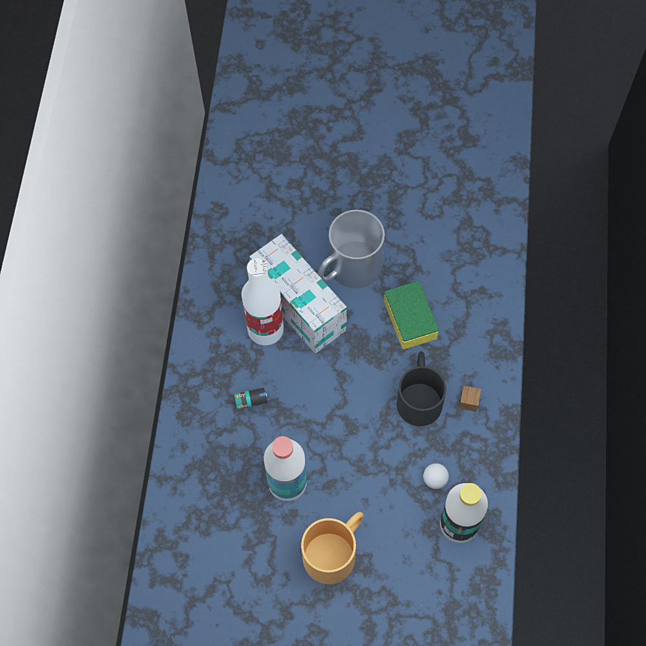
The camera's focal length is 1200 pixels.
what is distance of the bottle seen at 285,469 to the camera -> 1.75 meters
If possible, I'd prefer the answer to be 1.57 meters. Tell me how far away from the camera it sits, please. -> 1.75 meters
